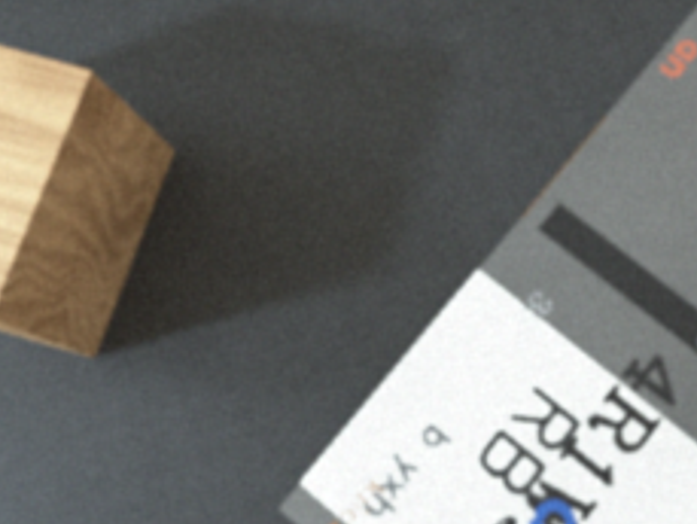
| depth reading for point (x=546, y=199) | 22.7 cm. |
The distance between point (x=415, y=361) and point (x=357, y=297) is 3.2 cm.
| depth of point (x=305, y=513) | 23 cm. |
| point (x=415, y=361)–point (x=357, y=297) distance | 3.2 cm. |
